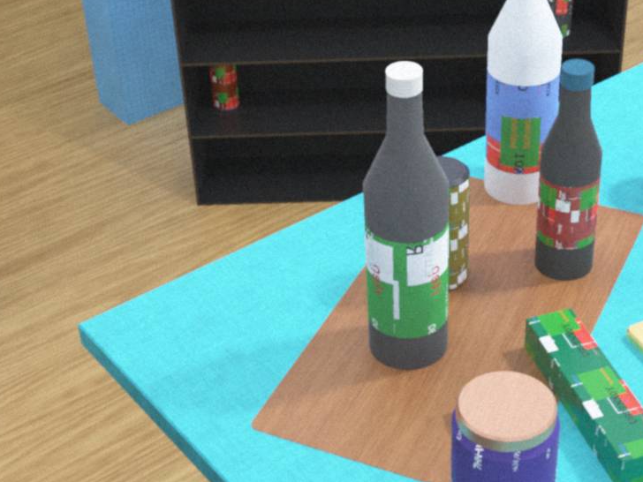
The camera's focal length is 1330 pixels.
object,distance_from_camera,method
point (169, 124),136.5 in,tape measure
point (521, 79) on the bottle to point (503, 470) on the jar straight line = 22.7 in
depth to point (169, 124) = 136.5 in
